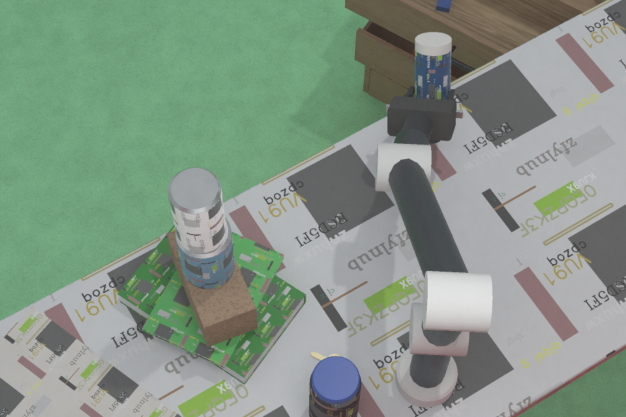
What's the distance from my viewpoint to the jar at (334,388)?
1.58 m
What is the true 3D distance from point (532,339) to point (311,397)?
0.37 m
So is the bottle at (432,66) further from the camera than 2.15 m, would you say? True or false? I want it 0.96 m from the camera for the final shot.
false
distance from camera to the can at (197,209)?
1.47 m
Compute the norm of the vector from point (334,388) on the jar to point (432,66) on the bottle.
0.53 m
